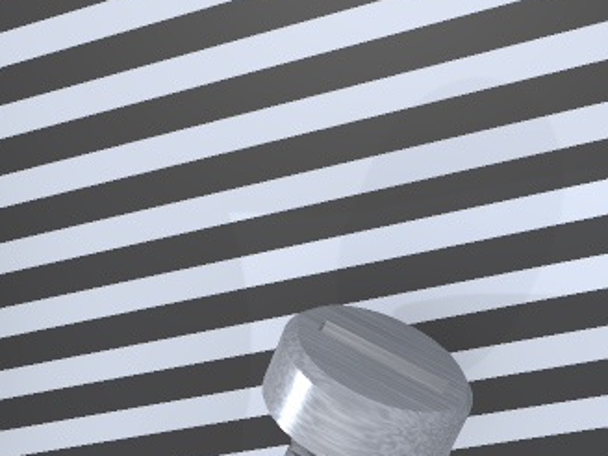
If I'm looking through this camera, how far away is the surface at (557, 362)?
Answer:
19.3 centimetres
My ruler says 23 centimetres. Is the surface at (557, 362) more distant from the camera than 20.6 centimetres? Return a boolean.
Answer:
true
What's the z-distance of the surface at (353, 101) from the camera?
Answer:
23 centimetres
